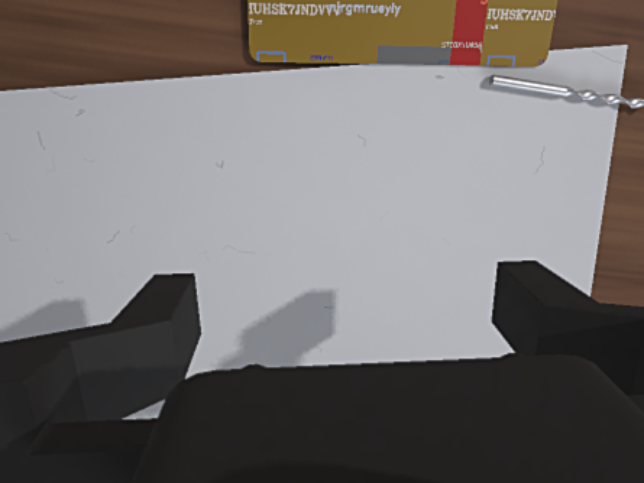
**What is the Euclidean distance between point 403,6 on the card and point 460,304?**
9.8cm

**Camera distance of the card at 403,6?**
12.9cm

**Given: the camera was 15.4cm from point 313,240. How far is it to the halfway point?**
7.7cm

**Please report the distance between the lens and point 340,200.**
14.9cm

